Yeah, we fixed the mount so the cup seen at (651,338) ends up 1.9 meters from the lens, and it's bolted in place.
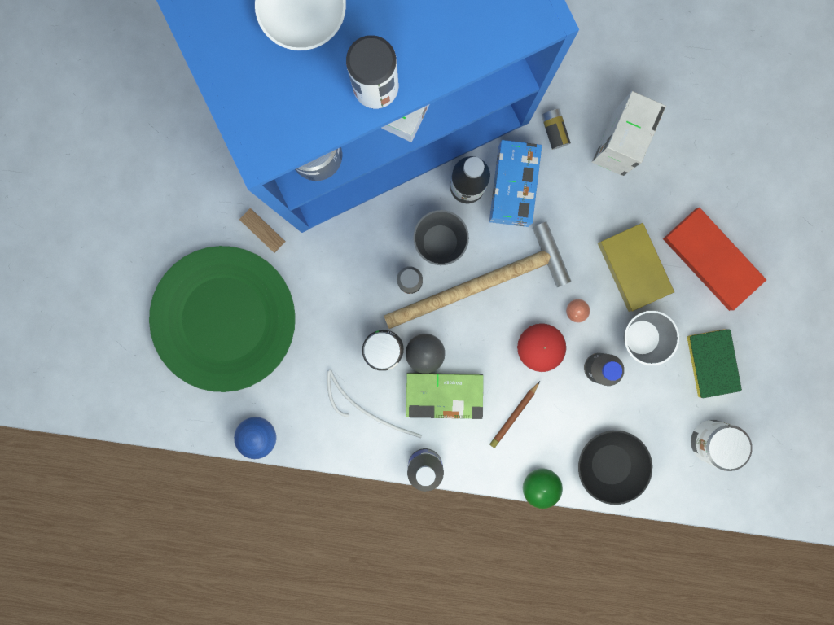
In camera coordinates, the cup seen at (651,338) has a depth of 1.9 meters.
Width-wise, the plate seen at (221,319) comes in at 0.24 meters.
